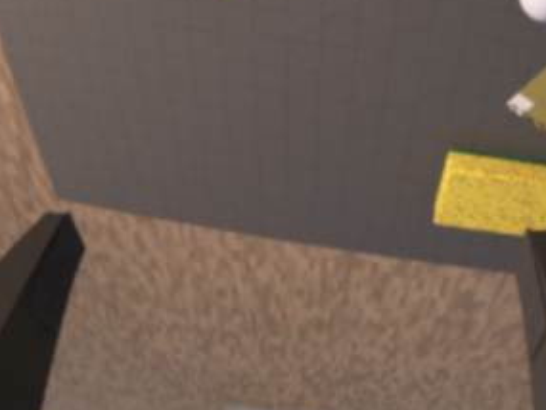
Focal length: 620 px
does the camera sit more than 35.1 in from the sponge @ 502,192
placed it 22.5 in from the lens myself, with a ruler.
No
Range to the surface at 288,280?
The camera is 97 in from the surface at 288,280.
